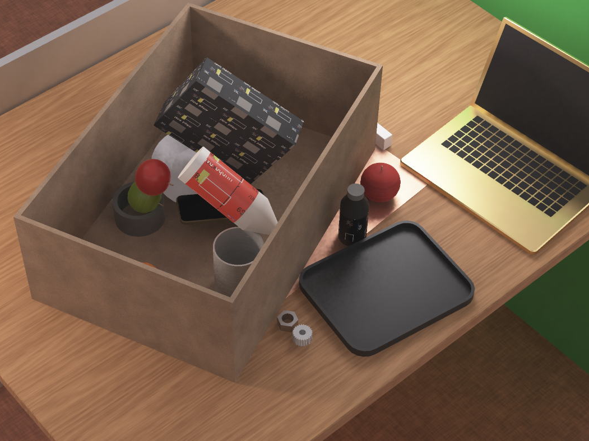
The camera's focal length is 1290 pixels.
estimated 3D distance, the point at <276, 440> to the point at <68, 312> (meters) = 0.4
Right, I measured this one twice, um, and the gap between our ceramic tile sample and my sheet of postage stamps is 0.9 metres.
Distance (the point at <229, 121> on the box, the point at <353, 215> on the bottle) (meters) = 0.3
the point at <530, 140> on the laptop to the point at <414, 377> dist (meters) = 0.9
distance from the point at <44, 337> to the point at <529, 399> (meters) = 1.4
